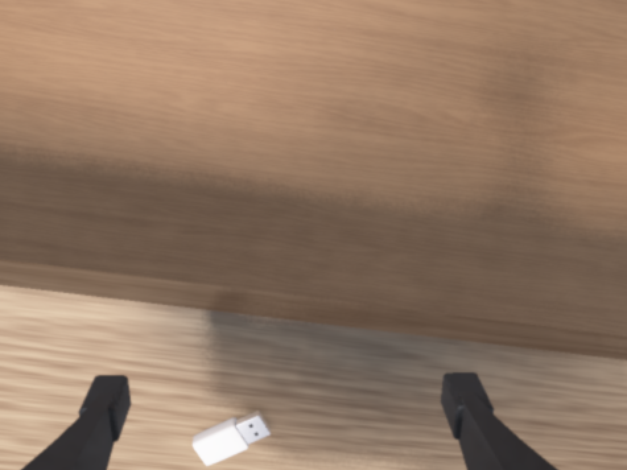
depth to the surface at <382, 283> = 1.124 m.
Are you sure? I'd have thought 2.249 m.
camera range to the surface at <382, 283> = 1.124 m.
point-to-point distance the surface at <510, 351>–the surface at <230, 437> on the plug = 0.134 m.
